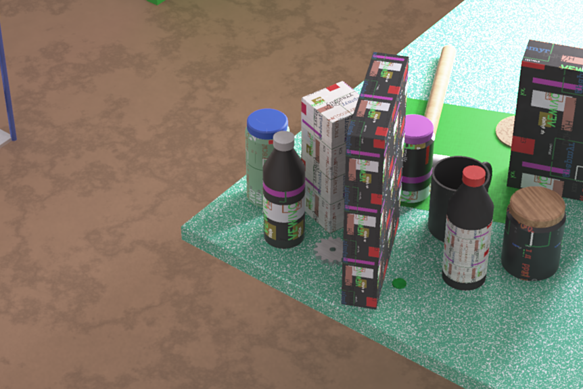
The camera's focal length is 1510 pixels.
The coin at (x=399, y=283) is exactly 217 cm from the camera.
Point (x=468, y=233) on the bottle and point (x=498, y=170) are 31 cm apart.
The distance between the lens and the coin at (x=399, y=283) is 217 cm.
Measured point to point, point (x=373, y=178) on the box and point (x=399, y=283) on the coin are 24 cm apart.
